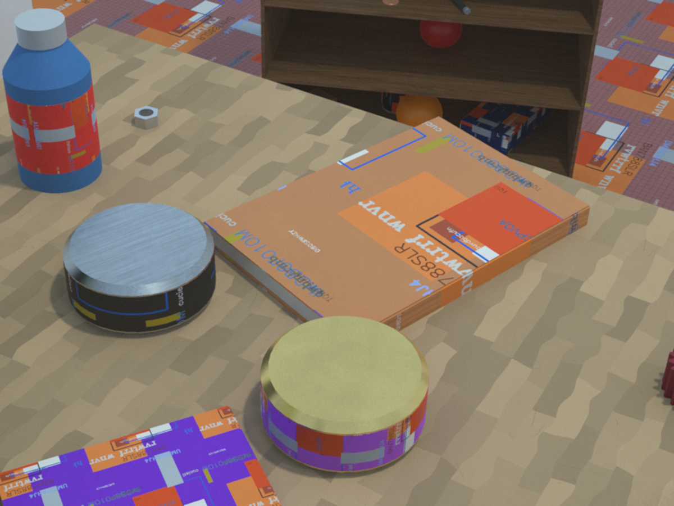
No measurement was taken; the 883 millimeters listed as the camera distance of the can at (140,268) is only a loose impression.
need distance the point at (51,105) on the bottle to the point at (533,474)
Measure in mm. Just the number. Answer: 366
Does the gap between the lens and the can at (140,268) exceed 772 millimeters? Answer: nope
